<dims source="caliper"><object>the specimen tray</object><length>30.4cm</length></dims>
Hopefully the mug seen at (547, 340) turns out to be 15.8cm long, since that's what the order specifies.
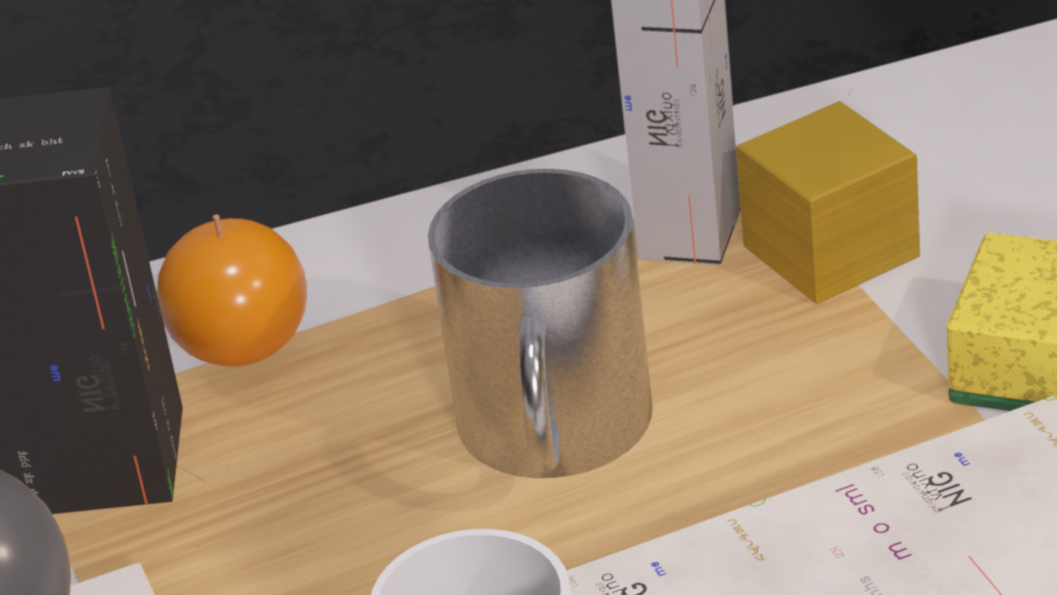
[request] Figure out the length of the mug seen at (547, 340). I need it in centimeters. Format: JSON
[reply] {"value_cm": 12.5}
